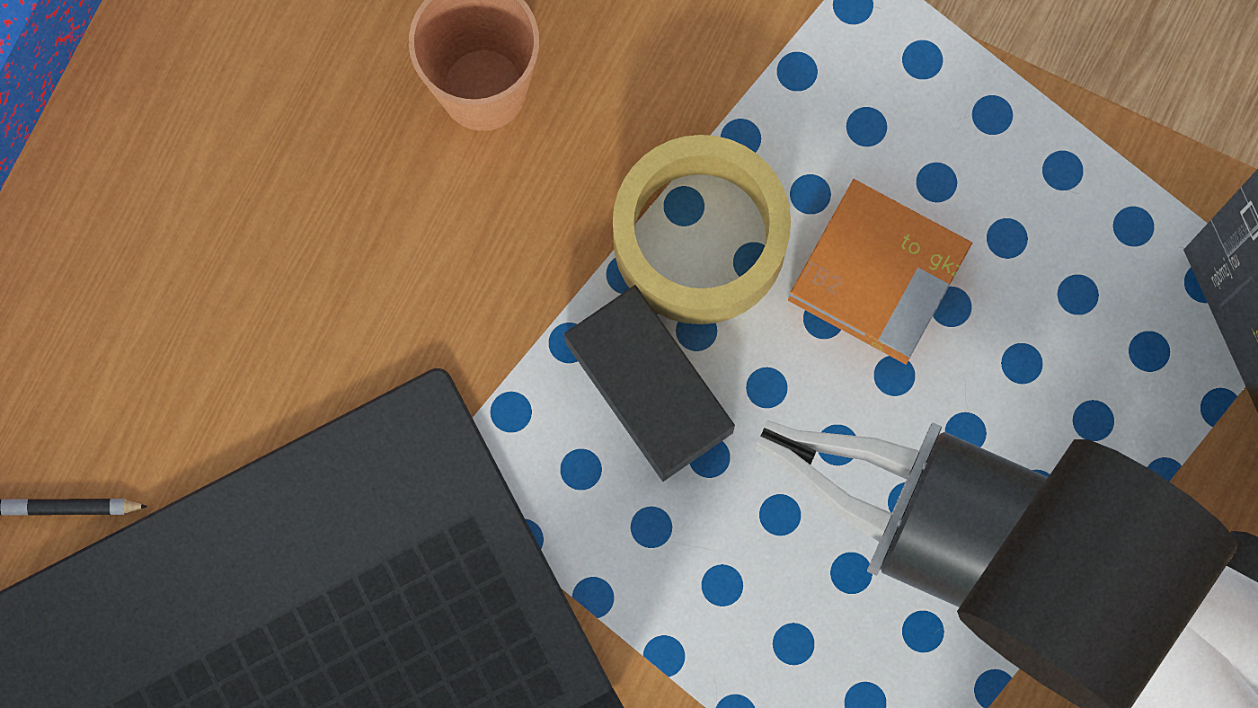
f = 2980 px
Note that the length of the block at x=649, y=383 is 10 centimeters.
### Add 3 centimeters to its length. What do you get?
That comes to 13 centimeters.

